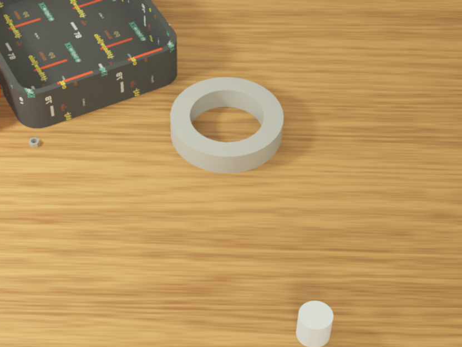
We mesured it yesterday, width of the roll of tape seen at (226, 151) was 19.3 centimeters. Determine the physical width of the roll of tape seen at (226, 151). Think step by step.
Physical span ≈ 19.3 cm (your figure)
No estimate is needed, so the answer is 19.3 cm.
